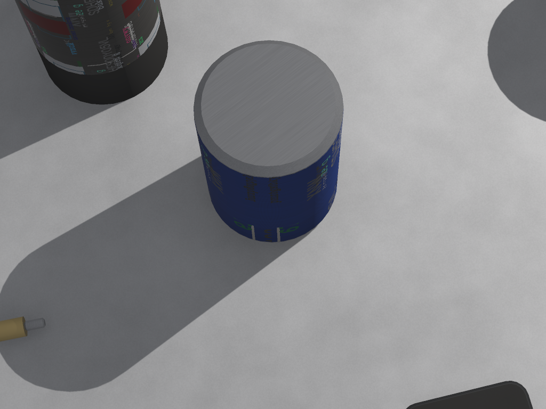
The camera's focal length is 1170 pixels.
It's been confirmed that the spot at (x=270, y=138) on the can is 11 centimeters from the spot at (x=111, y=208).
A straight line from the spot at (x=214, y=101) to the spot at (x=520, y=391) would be 17.2 centimeters long.
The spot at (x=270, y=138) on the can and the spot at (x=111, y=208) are 11 centimeters apart.
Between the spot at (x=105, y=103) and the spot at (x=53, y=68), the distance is 3.1 centimeters.
